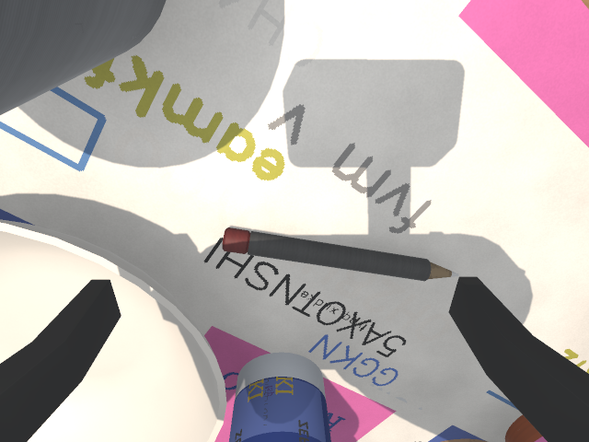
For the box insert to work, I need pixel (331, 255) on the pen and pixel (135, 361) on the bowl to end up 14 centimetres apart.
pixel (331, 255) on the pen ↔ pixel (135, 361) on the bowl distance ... 11.9 centimetres
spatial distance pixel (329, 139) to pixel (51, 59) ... 9.3 centimetres
